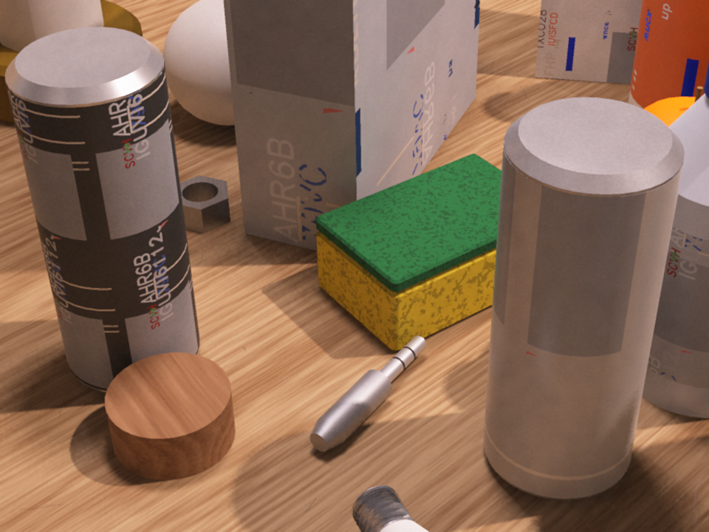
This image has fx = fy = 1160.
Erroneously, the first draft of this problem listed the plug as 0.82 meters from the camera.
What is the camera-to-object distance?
0.43 meters.
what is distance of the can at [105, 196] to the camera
0.393 meters.
